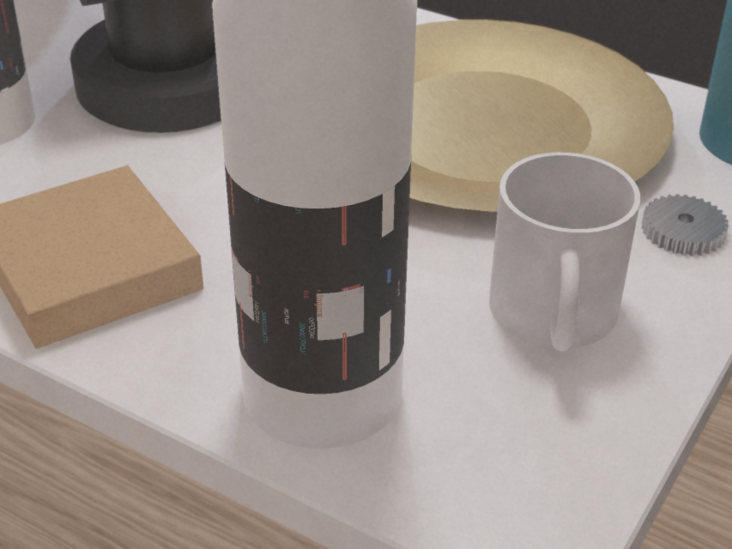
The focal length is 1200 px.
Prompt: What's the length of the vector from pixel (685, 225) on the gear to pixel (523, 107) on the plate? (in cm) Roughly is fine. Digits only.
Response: 18

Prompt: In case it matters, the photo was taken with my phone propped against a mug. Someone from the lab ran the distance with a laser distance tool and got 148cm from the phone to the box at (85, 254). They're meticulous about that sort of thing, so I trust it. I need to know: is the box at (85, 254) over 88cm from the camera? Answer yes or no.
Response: Yes

